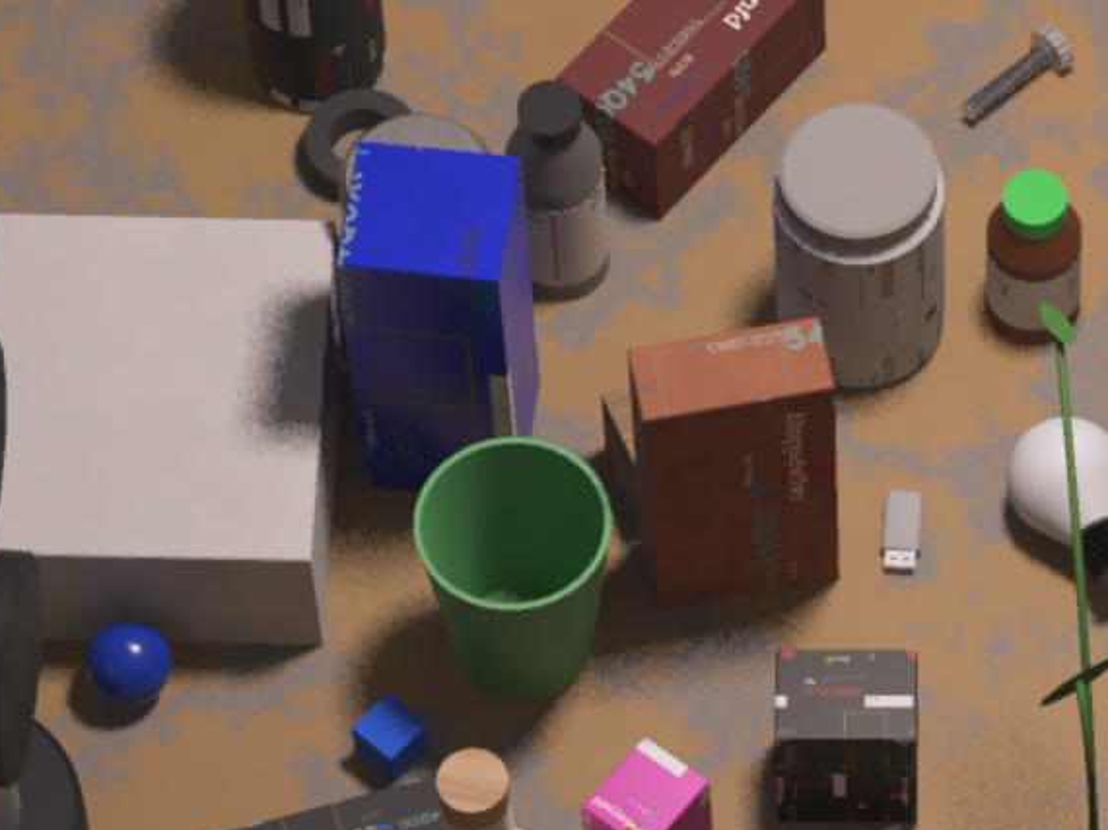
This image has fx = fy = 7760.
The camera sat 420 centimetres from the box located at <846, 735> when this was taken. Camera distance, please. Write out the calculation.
Depth ≈ 420.0 cm (given)
Answer: 420.0 cm
